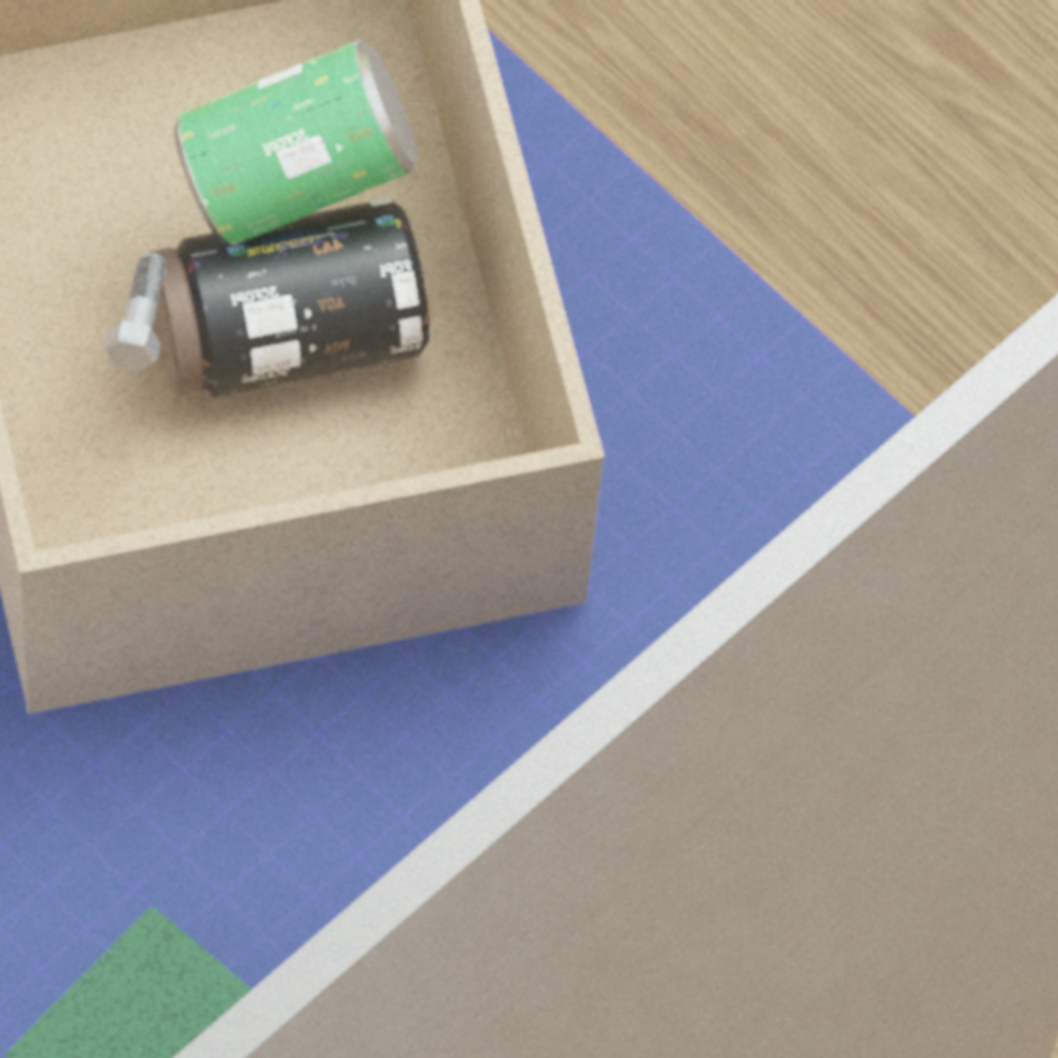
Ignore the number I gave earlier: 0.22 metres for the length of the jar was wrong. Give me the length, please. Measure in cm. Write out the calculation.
Distance from the camera ~ 345.4 cm
Edge pixels: (156, 326), (420, 274)
Span in pixels = sqrt((420 - 156)**2 + (326 - 274)**2) = 269 px
Focal length ~ 6590 px
Actual span = distance from the camera * span in pixels / focal length = 345.4 * 269 / 6590 = 14.1 cm
